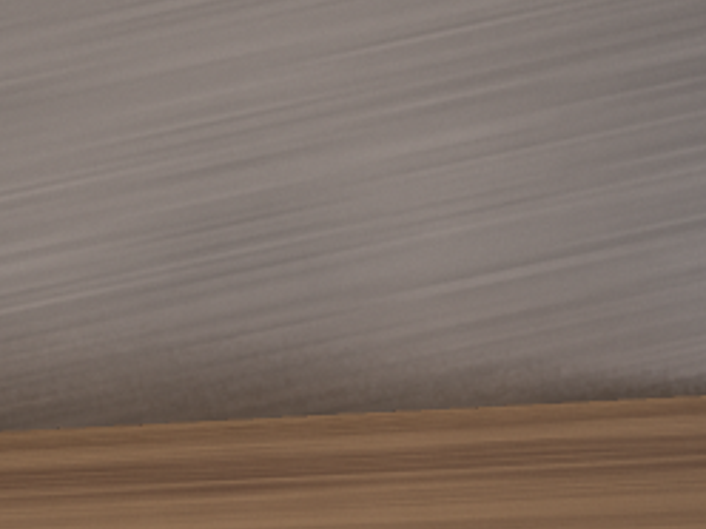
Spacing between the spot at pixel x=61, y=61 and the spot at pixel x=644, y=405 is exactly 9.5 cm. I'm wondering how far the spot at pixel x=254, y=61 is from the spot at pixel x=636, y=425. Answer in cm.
7.1
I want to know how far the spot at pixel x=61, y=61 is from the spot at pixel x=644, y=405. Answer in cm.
9.5
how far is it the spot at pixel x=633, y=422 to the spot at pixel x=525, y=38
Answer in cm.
5.6
